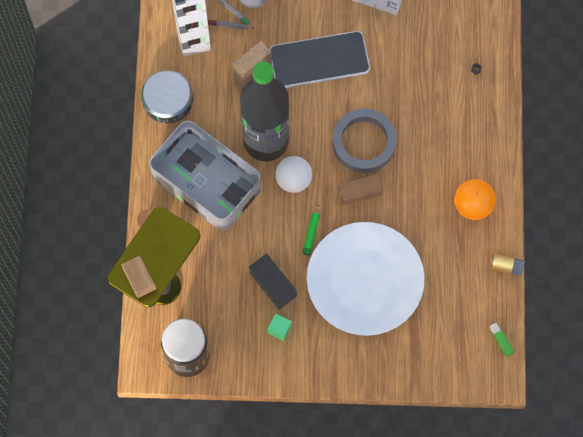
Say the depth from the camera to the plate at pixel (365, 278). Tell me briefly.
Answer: Around 2.72 m.
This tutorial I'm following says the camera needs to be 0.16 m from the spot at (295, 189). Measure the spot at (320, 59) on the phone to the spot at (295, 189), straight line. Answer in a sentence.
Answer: They're about 0.24 m apart.
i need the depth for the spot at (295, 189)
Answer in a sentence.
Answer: It's 2.73 m away.
